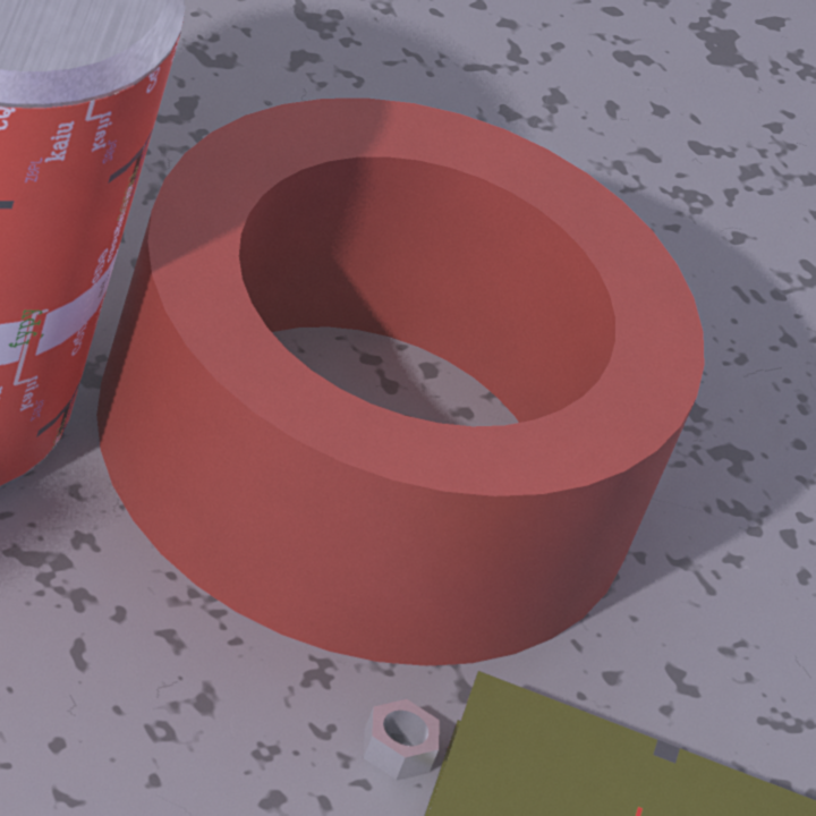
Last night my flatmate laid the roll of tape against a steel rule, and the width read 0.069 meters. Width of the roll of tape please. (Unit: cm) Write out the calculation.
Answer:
Physical span ≈ 6.9 cm (your figure)
So the width is 6.9 cm.
